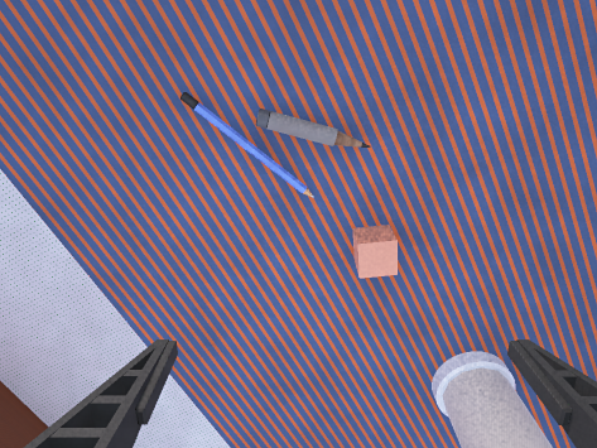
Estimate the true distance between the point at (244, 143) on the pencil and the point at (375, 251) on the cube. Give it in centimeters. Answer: 15.4 centimeters
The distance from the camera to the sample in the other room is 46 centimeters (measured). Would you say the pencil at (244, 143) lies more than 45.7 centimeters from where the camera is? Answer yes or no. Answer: No
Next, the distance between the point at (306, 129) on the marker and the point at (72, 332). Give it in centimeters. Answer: 118.8 centimeters
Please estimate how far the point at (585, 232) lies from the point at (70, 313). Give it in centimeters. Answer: 127.1 centimeters
